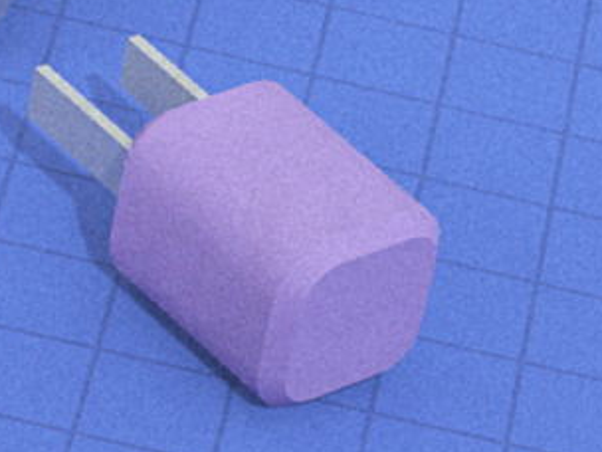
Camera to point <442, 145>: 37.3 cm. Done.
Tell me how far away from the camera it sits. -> 37.3 cm
